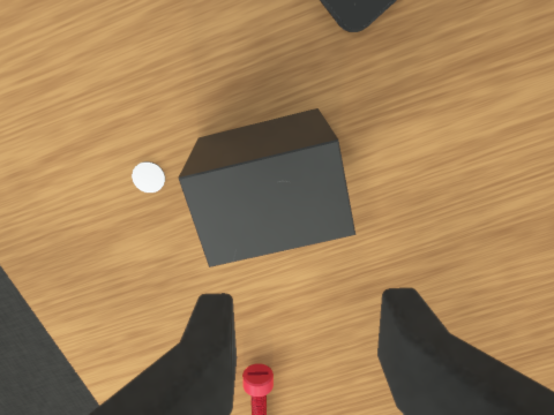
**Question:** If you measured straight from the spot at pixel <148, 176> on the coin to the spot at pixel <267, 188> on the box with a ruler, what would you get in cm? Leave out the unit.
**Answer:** 10.3

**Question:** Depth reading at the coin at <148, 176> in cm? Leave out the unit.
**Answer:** 26.8

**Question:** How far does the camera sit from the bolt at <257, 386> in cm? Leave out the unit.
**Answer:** 31.2

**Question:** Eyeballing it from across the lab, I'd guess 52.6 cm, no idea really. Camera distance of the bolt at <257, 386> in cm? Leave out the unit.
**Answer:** 31.2

